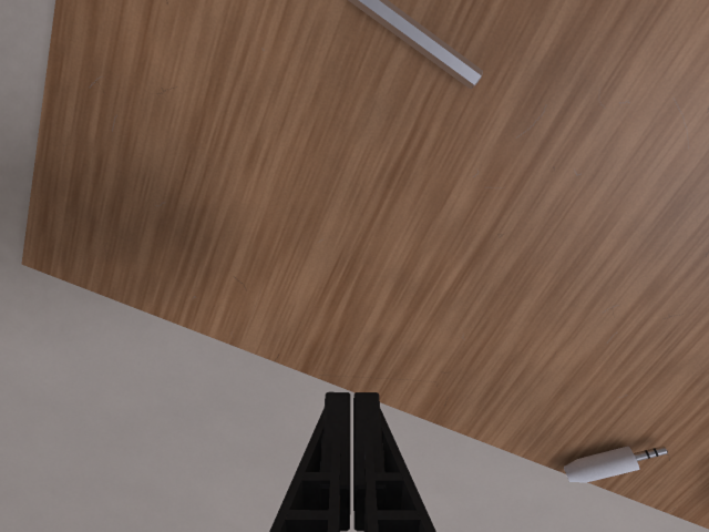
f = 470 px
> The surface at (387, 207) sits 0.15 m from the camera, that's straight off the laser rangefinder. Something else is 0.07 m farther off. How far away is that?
0.22 m
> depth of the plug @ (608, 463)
0.181 m
